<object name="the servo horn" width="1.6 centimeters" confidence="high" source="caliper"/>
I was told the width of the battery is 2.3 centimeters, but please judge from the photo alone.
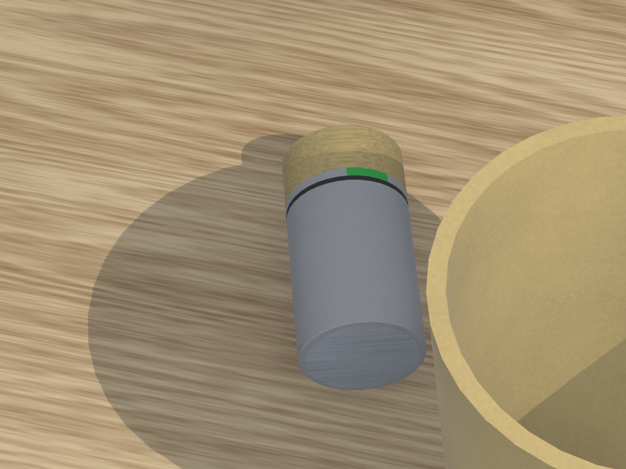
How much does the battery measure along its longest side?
around 5.6 centimeters

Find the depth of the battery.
around 40.3 centimeters

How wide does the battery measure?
around 2.5 centimeters

